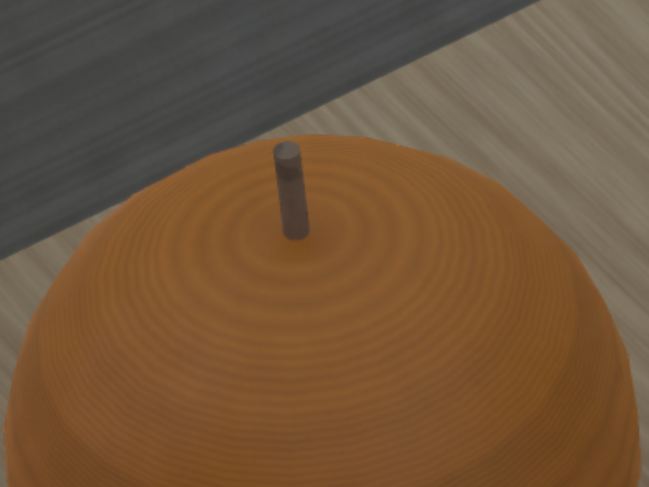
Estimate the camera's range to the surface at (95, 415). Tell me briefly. 0.616 meters from the camera.
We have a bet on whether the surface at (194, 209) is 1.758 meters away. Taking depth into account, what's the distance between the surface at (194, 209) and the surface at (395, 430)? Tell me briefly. My estimate is 0.032 meters.
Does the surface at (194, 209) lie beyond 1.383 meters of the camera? no
